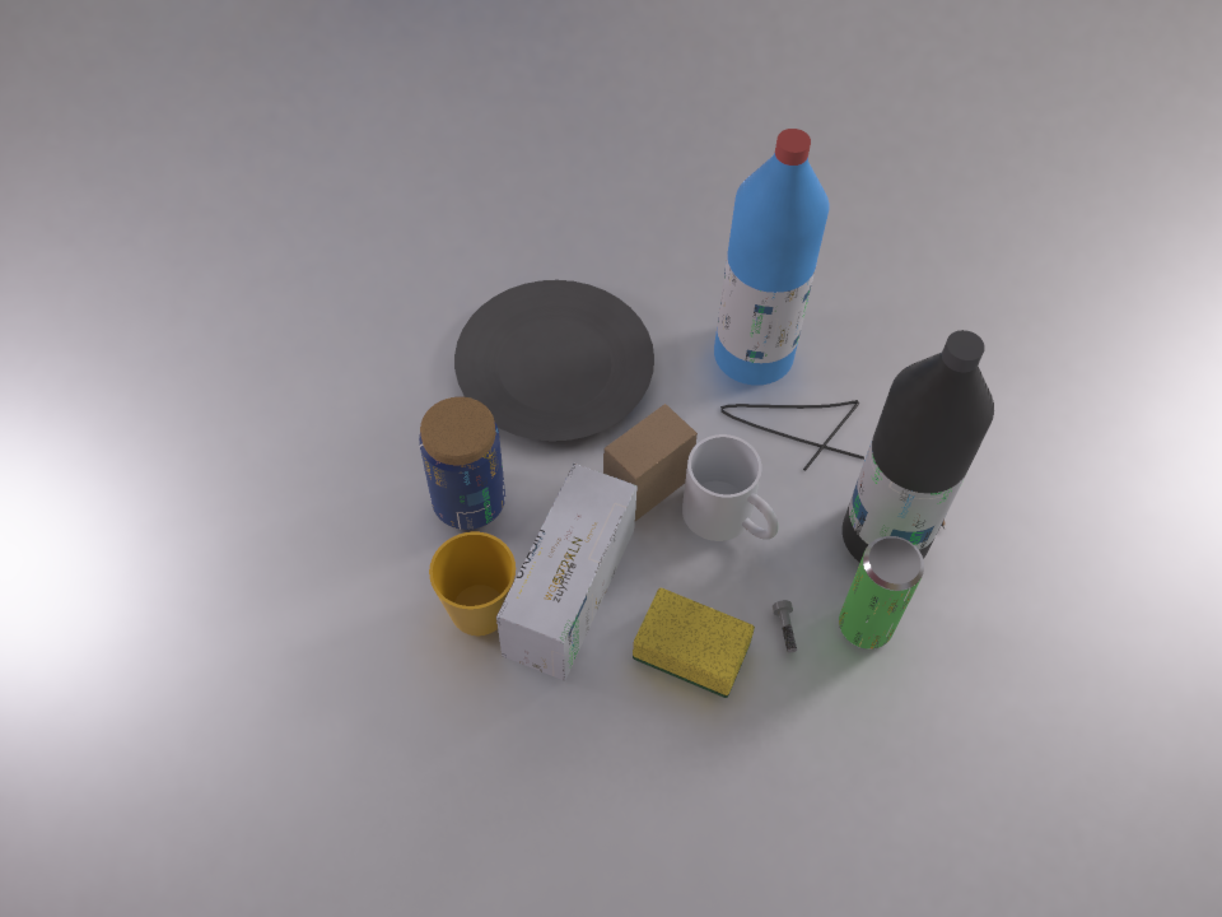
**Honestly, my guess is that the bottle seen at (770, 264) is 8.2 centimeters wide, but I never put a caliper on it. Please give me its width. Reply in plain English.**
The span of the bottle seen at (770, 264) from edge to edge is 8.4 centimeters.

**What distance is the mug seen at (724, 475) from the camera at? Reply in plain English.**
In camera coordinates, the mug seen at (724, 475) has a depth of 127.3 centimeters.

